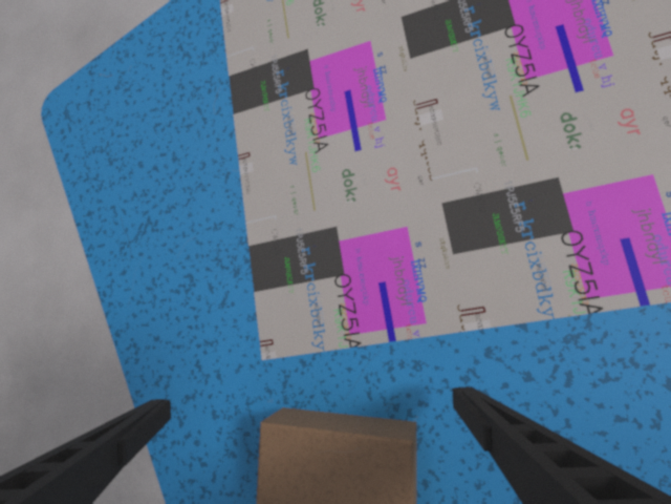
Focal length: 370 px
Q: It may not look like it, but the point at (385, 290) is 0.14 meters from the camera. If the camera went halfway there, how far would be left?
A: 0.07 meters
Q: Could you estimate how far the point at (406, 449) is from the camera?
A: 0.111 meters
